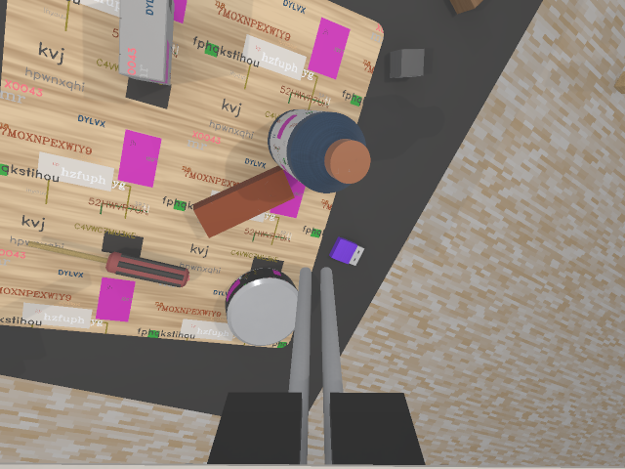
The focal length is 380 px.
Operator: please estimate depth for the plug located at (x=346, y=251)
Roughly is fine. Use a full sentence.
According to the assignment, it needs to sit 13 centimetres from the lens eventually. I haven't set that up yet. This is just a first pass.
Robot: Relative to the camera, the plug located at (x=346, y=251) sits at a depth of 45 centimetres.
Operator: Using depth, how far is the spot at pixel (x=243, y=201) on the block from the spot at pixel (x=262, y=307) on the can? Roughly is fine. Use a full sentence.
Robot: From the spot at pixel (x=243, y=201) on the block to the spot at pixel (x=262, y=307) on the can it is 12 centimetres.
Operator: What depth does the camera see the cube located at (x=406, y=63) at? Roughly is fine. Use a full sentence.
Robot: The camera depth at the cube located at (x=406, y=63) is 38 centimetres.
